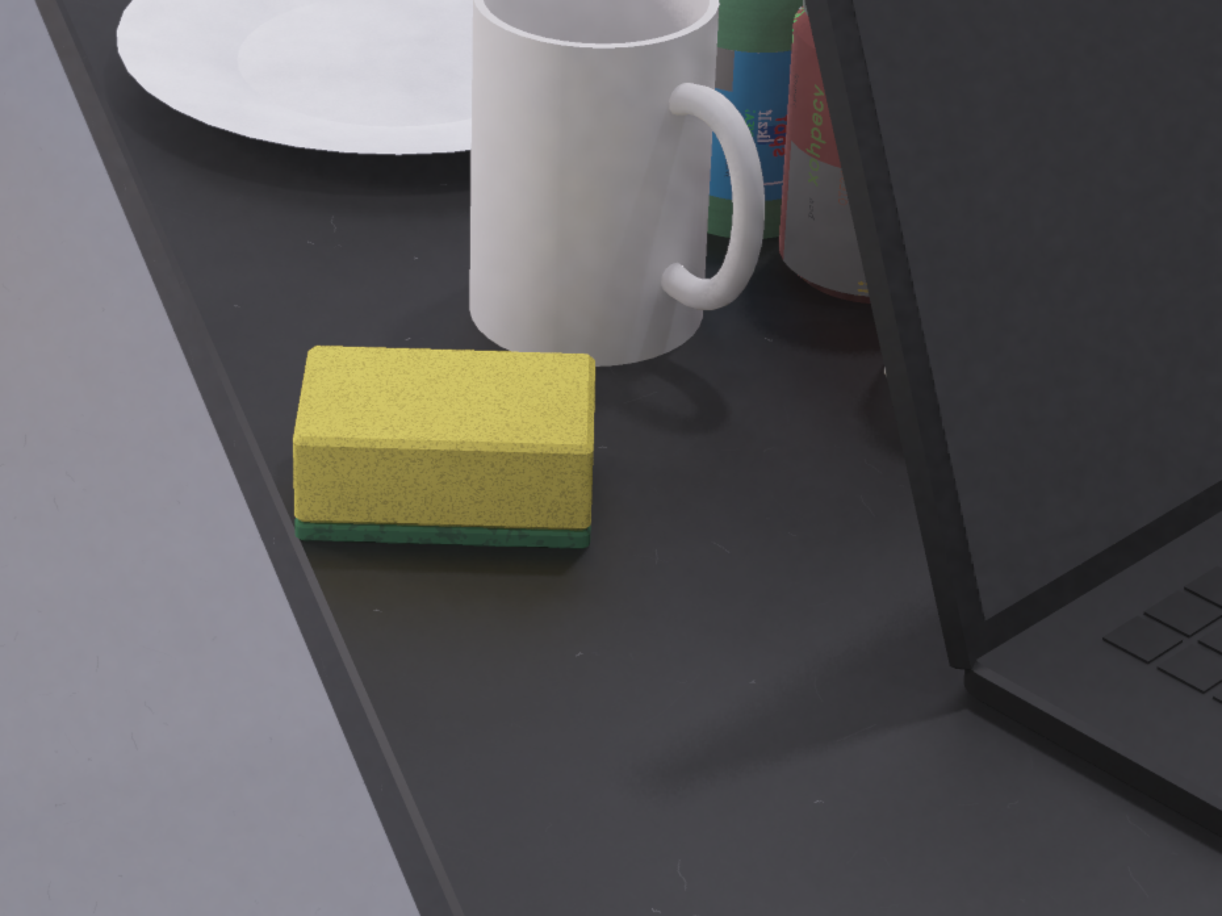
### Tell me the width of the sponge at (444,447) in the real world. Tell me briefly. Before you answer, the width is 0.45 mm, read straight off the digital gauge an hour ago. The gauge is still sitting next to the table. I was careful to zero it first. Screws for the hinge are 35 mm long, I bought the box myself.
About 88 mm, going by the photo. Is 0.45 mm a typo?

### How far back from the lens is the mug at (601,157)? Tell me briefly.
The camera is 1032 mm from the mug at (601,157).

